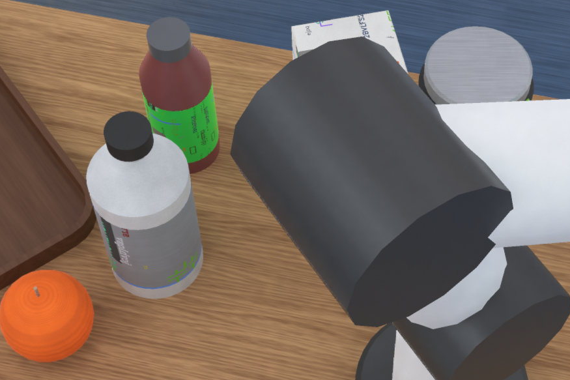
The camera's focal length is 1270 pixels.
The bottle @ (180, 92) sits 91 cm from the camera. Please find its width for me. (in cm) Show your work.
Depth ~ 91.0 cm (from the question)
Edges: (144, 102), (212, 89)
Apparent size = sqrt((212 - 144)**2 + (102 - 89)**2) = 69 px
Physical size = depth * apparent size / focal length = 91.0 * 69 / 1270 = 4.9 cm
